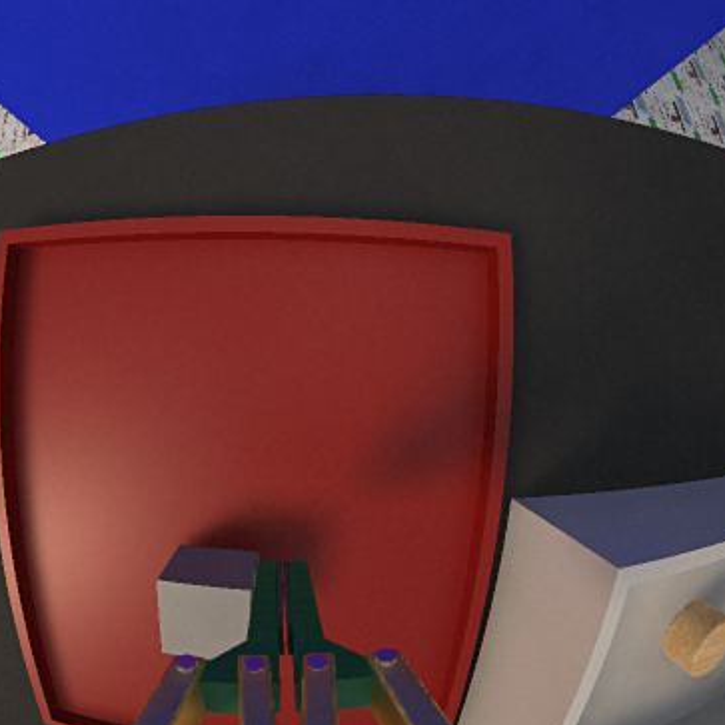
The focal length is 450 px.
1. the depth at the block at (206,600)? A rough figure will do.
13 cm.
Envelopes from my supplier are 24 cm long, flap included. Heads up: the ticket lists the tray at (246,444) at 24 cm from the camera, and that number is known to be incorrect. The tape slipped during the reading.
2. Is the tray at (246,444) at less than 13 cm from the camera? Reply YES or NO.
NO.
